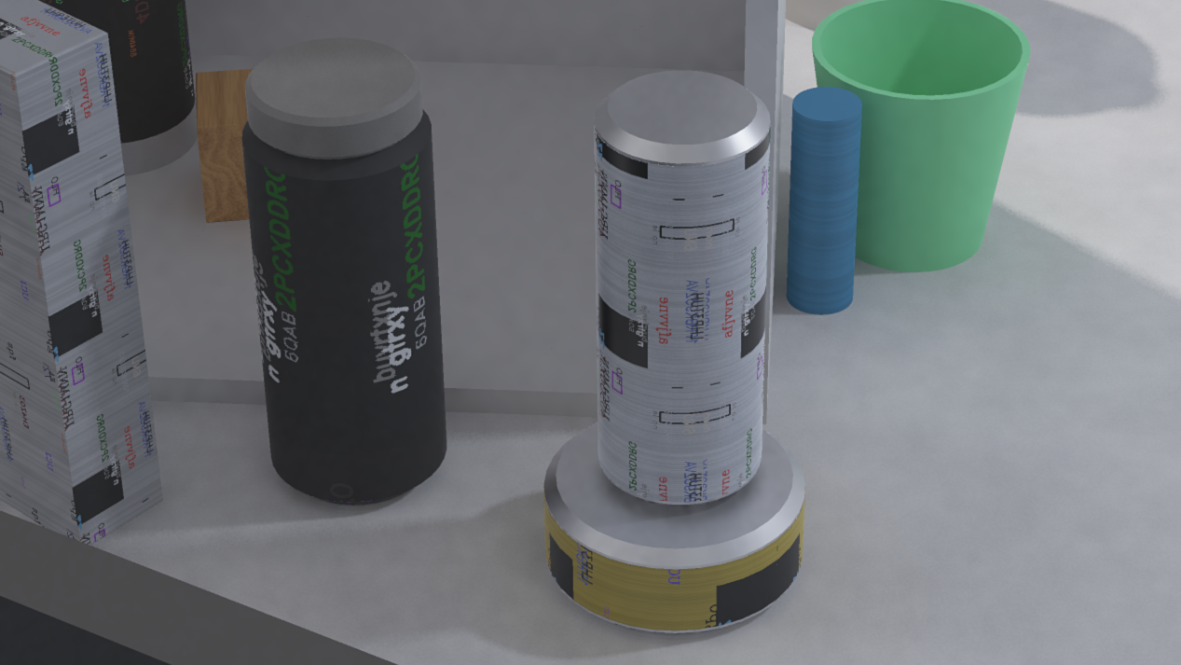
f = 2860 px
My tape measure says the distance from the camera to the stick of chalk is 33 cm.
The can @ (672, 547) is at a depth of 90 cm.
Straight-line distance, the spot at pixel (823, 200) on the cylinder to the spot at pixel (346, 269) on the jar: 21 cm.
